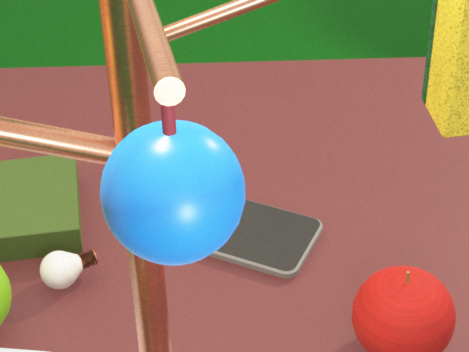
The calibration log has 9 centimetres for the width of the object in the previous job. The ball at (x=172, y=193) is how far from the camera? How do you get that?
Physical span ≈ 3.9 cm
Opposite edges: (99, 192), (245, 192)
Span in pixels = 245 - 99 = 146 px
Focal length ≈ 1050 px
Depth = focal length * physical span / span in pixels = 1050 * 3.9 / 146 = 28.0 cm
